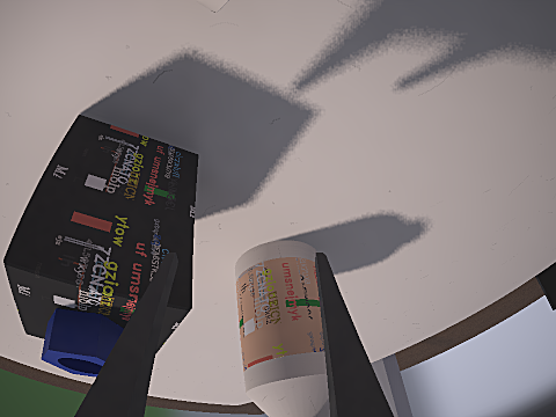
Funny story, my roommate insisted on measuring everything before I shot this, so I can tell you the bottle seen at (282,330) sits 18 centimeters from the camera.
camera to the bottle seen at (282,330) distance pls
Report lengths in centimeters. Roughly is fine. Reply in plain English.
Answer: Using the given value, 18 centimeters.
